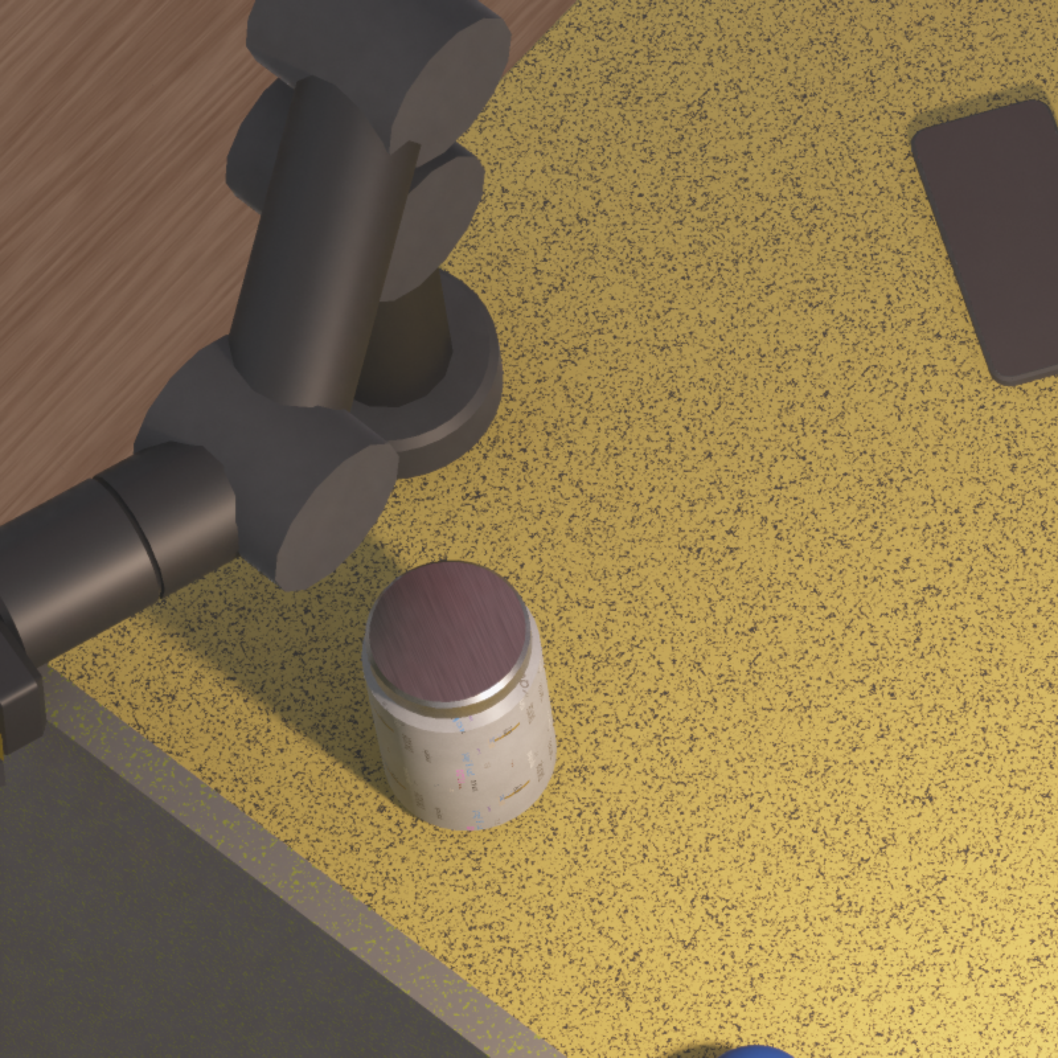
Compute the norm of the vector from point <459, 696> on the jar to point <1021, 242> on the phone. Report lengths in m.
0.4
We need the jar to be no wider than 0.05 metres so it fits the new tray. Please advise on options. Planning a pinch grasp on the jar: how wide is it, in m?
0.08
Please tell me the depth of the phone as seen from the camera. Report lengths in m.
3.16
